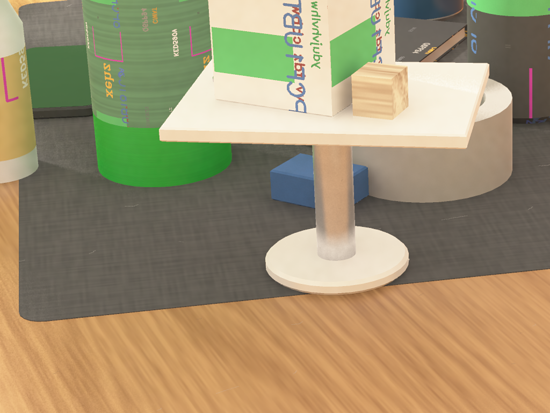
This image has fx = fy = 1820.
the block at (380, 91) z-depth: 945 mm
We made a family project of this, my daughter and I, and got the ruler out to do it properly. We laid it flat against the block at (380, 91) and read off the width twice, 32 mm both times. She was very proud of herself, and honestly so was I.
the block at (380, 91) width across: 32 mm
